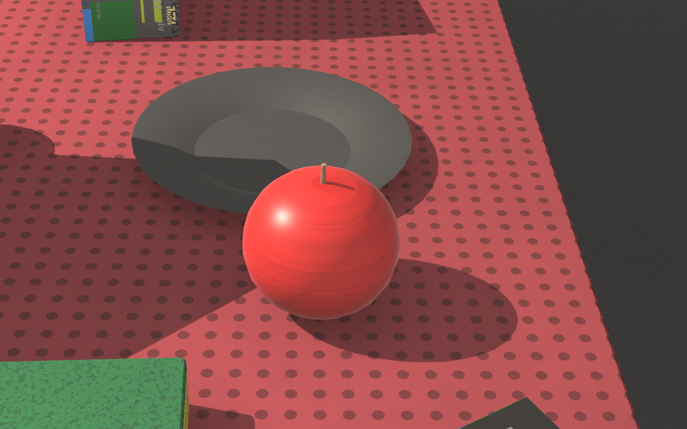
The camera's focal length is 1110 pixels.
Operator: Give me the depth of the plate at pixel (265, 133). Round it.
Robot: In camera coordinates, the plate at pixel (265, 133) has a depth of 27 inches.
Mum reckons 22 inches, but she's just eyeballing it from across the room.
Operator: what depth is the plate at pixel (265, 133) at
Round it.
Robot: The camera sees the plate at pixel (265, 133) at a depth of 27 inches.
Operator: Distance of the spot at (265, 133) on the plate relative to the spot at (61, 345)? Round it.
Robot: Between the spot at (265, 133) on the plate and the spot at (61, 345), the distance is 8 inches.
